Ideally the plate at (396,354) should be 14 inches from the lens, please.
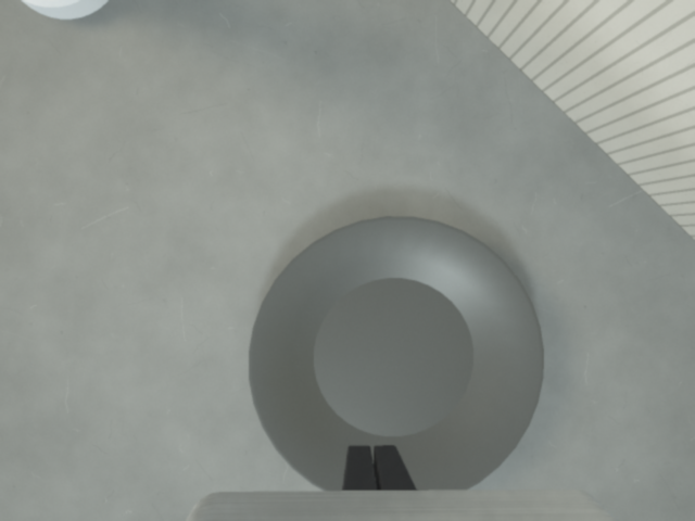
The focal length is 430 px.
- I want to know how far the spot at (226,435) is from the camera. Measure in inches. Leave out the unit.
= 14
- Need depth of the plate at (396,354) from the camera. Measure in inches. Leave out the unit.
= 13.9
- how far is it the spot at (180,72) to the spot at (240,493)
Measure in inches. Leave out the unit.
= 13.6
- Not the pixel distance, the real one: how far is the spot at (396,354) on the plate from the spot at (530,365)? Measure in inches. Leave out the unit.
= 4.1
